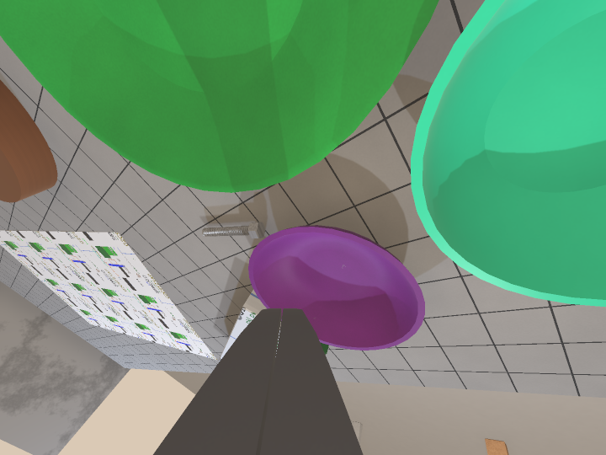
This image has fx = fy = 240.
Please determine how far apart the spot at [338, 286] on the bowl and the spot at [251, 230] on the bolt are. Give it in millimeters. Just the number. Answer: 64
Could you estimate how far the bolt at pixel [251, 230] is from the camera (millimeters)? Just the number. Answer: 140
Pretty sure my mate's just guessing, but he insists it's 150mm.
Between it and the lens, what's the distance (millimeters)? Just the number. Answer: 140
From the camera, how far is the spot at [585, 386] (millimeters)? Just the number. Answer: 137
